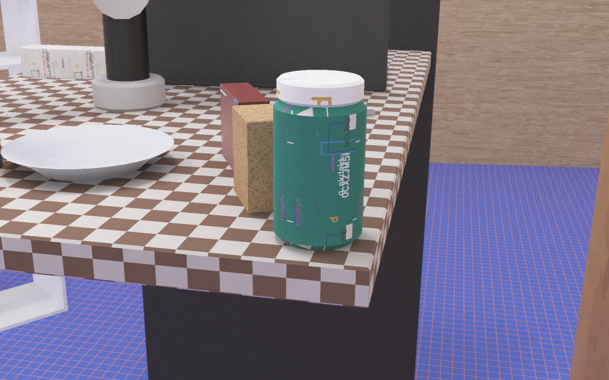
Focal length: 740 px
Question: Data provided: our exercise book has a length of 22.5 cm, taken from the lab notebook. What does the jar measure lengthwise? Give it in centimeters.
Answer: ~12.4 centimeters.

